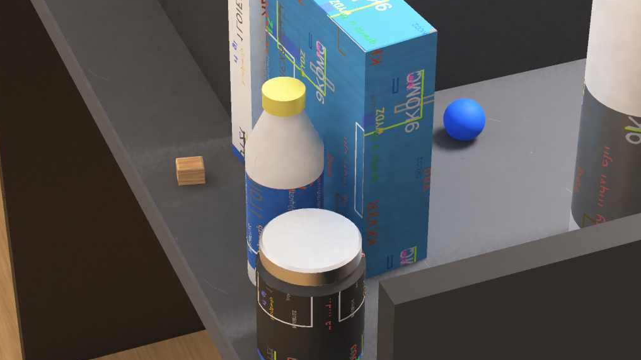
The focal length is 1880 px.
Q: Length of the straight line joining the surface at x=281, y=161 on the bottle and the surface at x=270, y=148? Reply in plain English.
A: 0.01 metres or so.
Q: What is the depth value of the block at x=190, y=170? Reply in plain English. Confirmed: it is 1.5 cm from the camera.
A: I think there's been a mix-up: it looks like 1.46 metres, not 1.5 cm.
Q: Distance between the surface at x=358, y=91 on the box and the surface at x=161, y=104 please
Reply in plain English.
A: Straight line: 0.32 metres.
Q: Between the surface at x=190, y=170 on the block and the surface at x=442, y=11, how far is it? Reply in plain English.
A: Looks like 0.25 metres.
